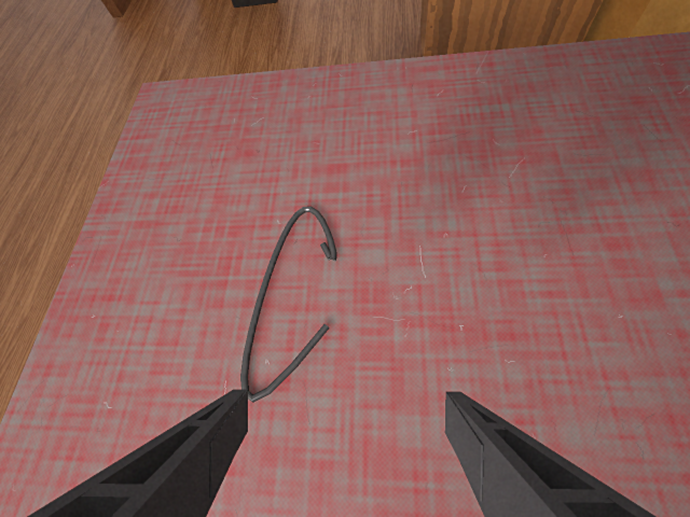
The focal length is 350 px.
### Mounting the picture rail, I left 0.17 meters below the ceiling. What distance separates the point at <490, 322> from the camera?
Roughly 0.23 meters.

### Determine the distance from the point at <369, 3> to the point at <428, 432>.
Roughly 1.91 meters.

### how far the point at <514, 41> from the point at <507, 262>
Roughly 1.4 meters.

